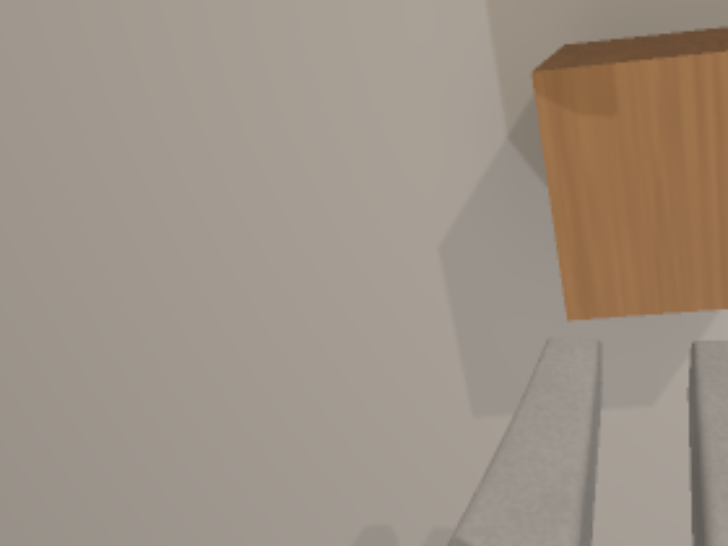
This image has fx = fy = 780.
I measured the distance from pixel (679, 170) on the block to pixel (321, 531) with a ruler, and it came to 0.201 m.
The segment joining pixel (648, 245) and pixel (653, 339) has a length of 0.076 m.
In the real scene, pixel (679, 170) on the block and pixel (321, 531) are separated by 0.201 m, point to point.
